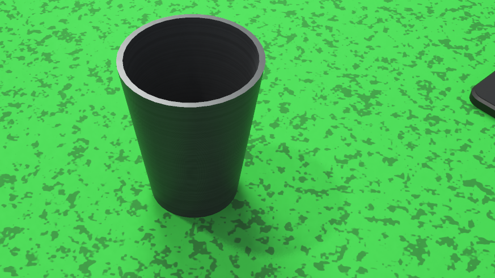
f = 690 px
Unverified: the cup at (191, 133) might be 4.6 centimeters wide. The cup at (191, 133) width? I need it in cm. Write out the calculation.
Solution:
Depth ≈ 33.0 cm
Opposite edges: (126, 100), (250, 127)
Size in pixels = √((250 - 126)² + (127 - 100)²) = 127 px
True size = depth × size in pixels / focal length = 33.0 × 127 / 690 = 6.1 cm
